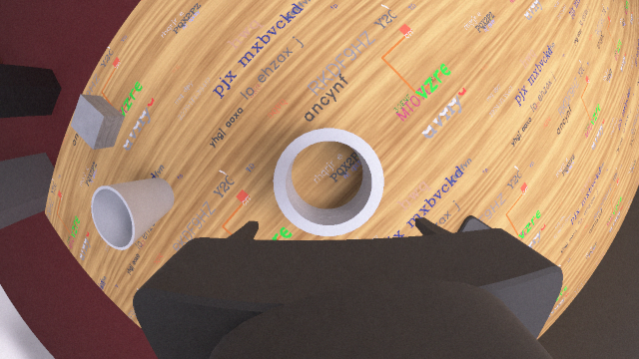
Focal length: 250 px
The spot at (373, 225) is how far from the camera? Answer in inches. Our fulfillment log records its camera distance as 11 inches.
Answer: 11 inches
